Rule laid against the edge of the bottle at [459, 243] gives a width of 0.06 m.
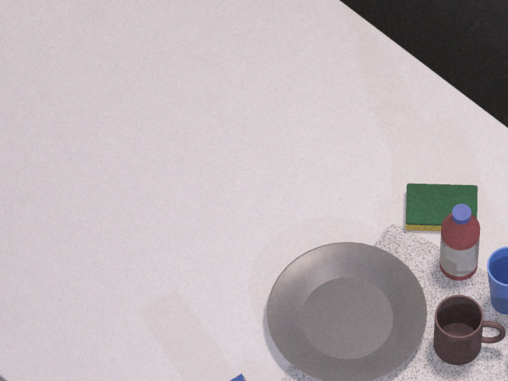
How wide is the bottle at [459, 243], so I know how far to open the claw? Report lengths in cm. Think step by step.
Physical span = 6.0 cm, as given
Answer: 6.0 cm
